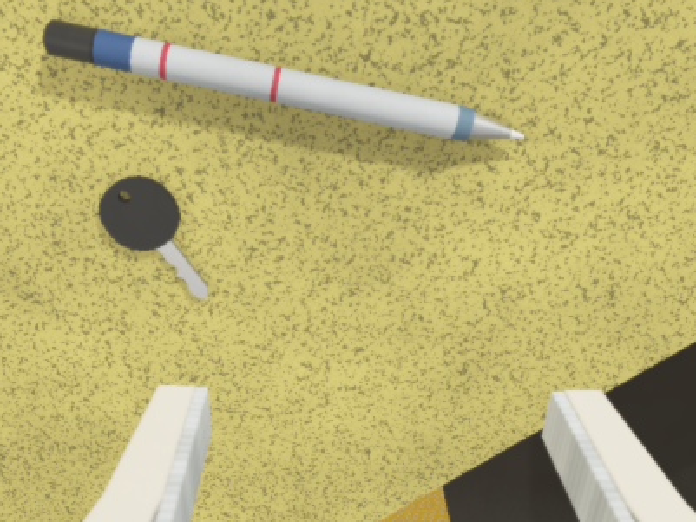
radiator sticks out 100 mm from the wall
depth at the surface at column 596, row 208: 200 mm
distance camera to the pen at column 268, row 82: 167 mm
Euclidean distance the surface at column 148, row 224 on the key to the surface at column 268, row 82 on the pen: 63 mm
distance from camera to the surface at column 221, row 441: 244 mm
